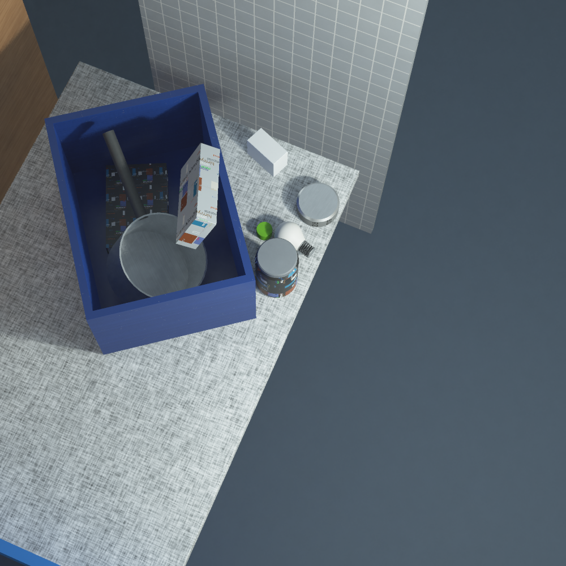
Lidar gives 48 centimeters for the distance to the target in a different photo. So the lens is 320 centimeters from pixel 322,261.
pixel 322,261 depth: 320 centimeters
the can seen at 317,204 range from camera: 220 centimeters
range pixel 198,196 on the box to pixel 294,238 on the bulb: 27 centimeters
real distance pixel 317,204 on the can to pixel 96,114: 46 centimeters
